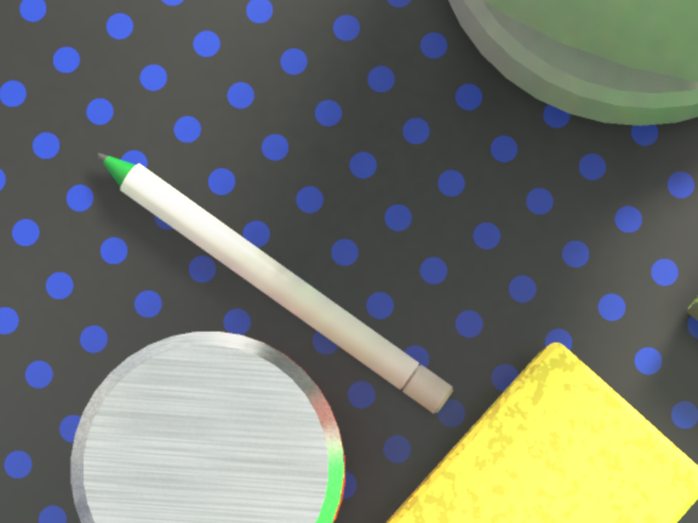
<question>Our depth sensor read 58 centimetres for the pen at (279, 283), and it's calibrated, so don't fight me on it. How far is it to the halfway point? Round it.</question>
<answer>29 centimetres</answer>
